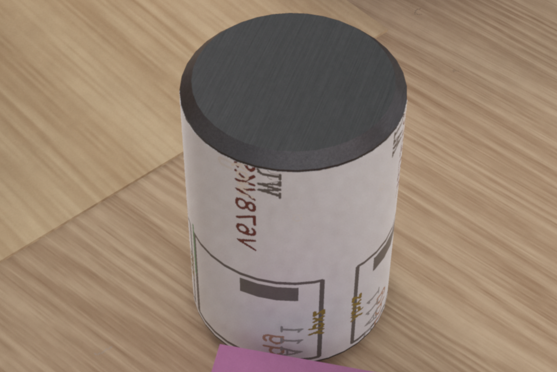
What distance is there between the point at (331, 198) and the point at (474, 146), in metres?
0.16 metres.
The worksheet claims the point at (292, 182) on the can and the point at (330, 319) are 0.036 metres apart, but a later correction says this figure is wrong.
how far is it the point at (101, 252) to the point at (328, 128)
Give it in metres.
0.145 metres.
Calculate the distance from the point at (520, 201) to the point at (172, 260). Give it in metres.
0.144 metres.
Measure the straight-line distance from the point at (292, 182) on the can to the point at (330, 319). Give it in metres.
0.074 metres.
